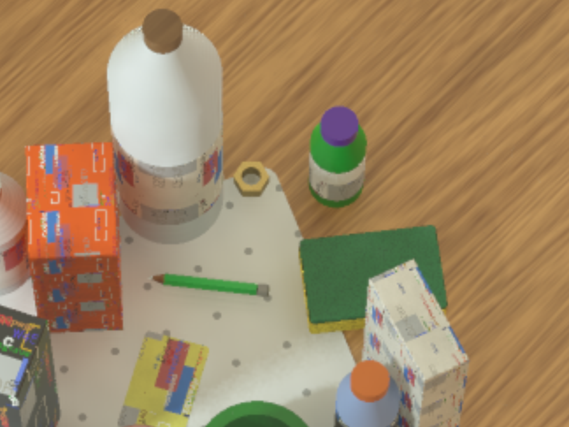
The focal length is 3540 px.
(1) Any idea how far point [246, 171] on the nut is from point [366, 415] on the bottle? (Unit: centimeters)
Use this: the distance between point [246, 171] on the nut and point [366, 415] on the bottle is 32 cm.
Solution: 32
